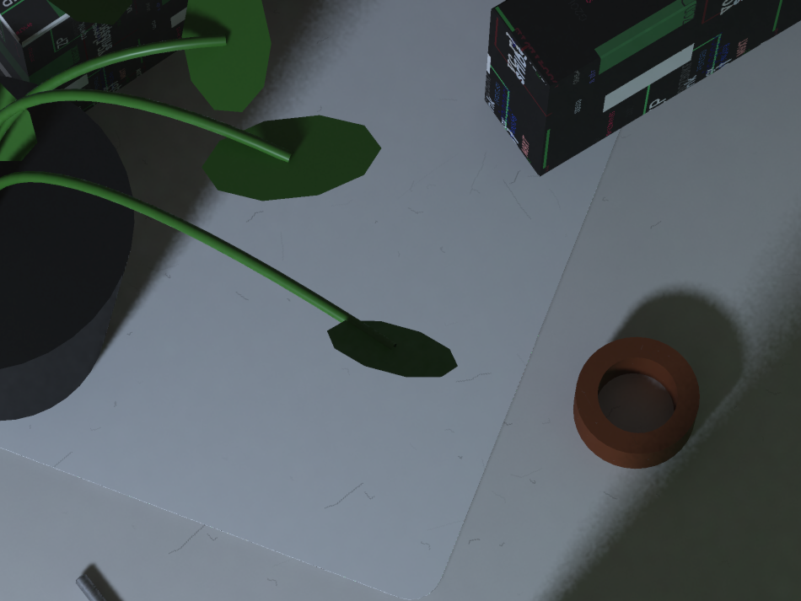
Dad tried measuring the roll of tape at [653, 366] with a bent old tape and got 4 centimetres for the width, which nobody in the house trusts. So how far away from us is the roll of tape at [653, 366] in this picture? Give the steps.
Actual size ≈ 4.9 cm
Endpoints: (576, 388), (695, 417)
Apparent size = √((695 − 576)² + (417 − 388)²) = 122 px
Focal length ≈ 3550 px
Distance from the camera = focal length × actual size ÷ apparent size = 3550 × 4.9 ÷ 122 = 142.6 cm
